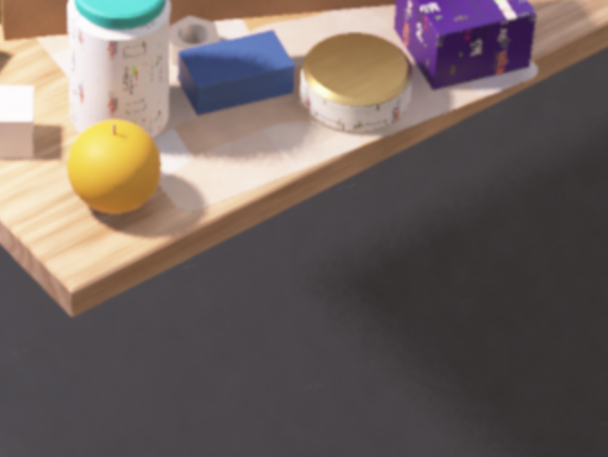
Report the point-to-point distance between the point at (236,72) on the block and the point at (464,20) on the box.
18 cm
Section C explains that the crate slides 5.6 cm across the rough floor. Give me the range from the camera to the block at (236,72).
234 cm
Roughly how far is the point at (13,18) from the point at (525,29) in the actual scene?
40 cm
